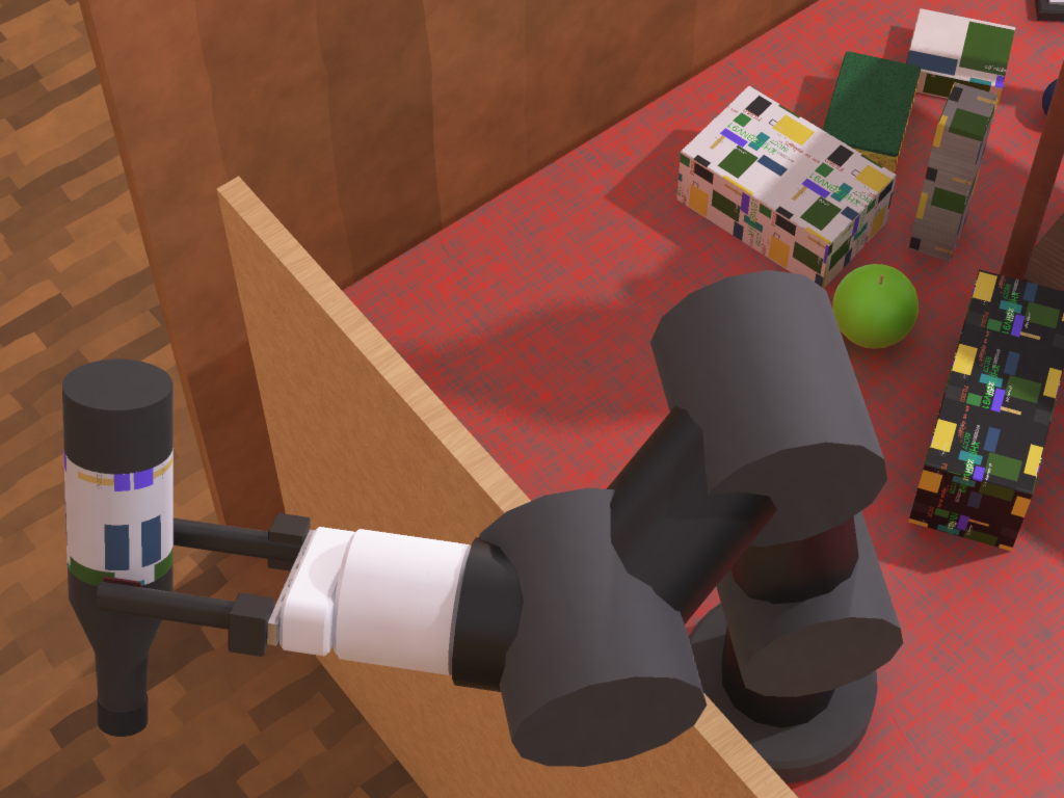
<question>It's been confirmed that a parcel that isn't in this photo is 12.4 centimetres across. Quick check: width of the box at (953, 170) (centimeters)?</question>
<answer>Around 3.9 centimetres, I'd say.</answer>
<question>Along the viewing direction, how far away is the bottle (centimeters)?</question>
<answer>About 116.5 centimetres.</answer>
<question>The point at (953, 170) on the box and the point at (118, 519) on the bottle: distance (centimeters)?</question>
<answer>Roughly 80.9 centimetres in a straight line.</answer>
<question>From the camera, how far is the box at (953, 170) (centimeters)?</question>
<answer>I'd estimate 168.5 centimetres.</answer>
